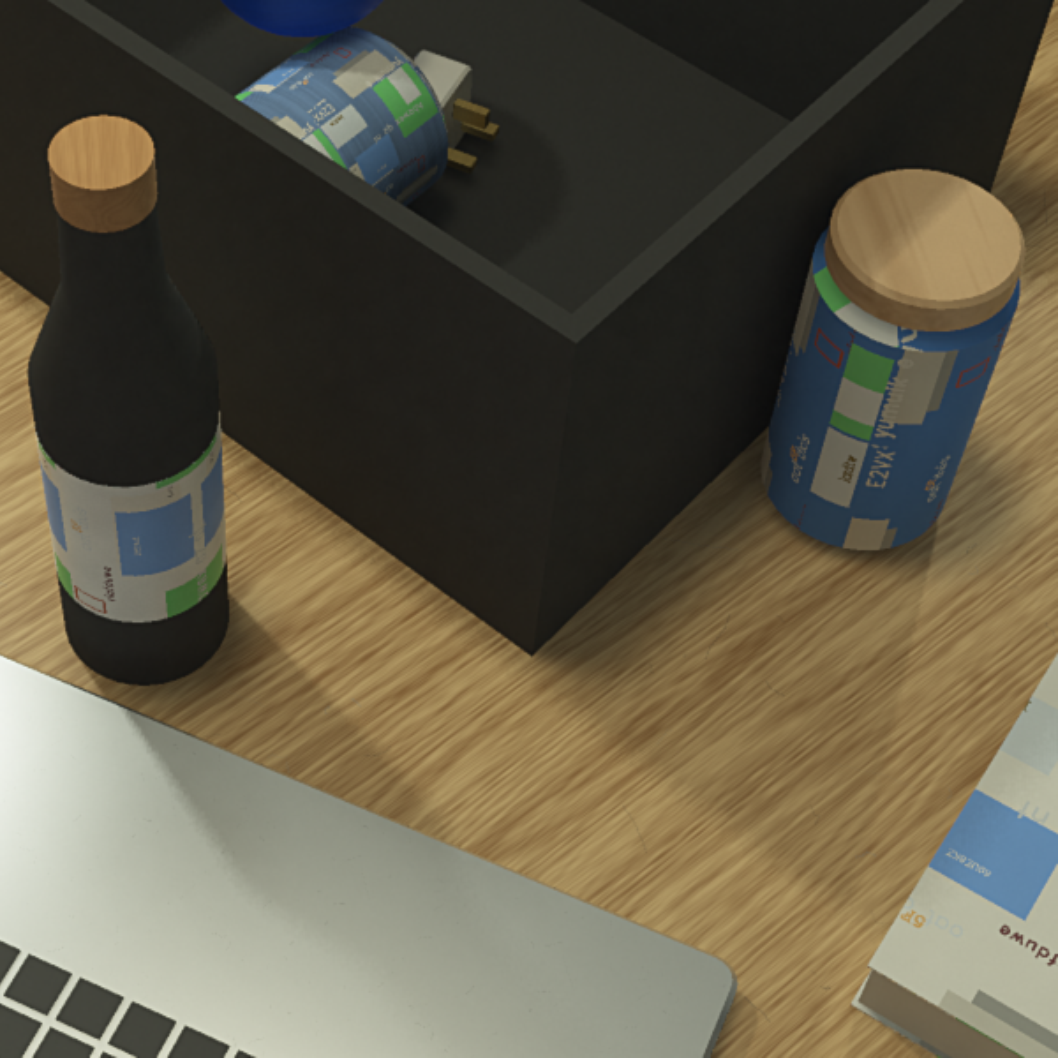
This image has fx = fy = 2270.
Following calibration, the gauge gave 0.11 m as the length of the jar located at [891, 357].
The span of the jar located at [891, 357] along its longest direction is 0.11 m.
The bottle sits 0.532 m from the camera.
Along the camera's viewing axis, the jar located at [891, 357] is 0.581 m out.
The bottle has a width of 0.044 m.
